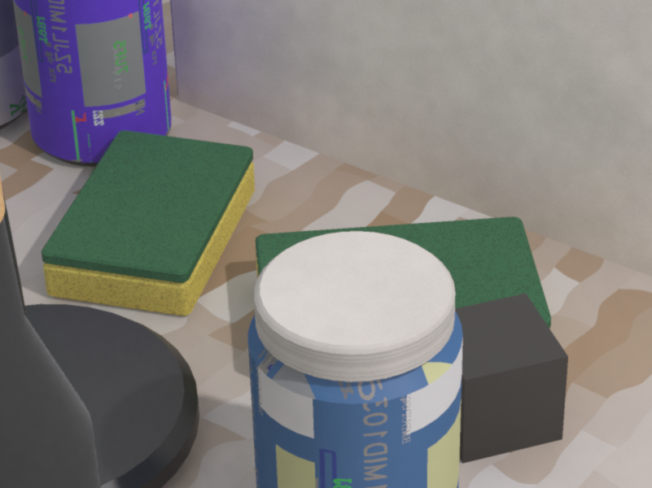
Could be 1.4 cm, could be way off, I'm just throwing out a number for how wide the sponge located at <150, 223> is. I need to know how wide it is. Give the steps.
Depth ≈ 82.7 cm
Edges: (68, 209), (231, 233)
Size in pixels = √((231 − 68)² + (233 − 209)²) = 165 px
Focal length ≈ 1920 px
Real size = depth × size in pixels / focal length = 82.7 × 165 / 1920 = 7.1 cm
